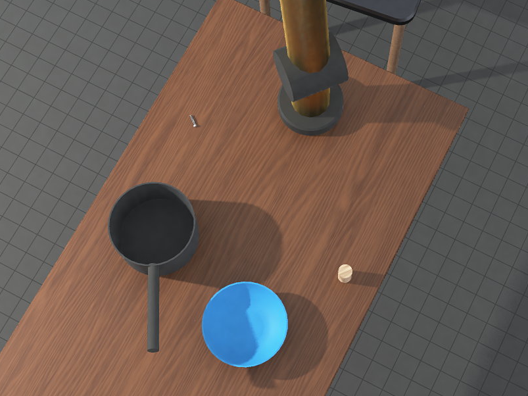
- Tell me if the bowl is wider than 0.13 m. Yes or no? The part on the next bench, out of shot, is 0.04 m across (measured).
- Yes.
